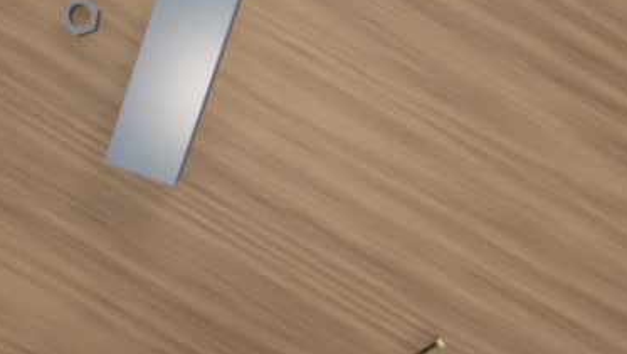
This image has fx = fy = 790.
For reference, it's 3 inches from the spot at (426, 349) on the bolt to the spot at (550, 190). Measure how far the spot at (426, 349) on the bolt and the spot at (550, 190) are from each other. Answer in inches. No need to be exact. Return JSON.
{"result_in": 3}
